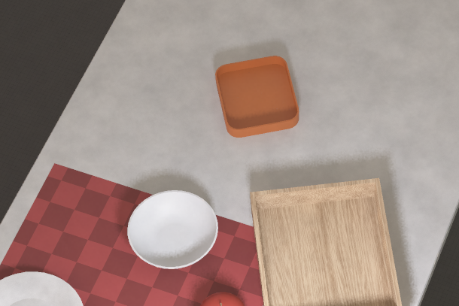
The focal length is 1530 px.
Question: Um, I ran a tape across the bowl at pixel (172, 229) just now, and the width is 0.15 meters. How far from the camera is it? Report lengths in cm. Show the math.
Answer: True size ≈ 15.0 cm (as stated)
Opposite edges: (127, 229), (217, 229)
Size in the image = 217 − 127 = 90 px
Depth = focal length × true size / size in the image = 1530 × 15.0 / 90 = 255.0 cm
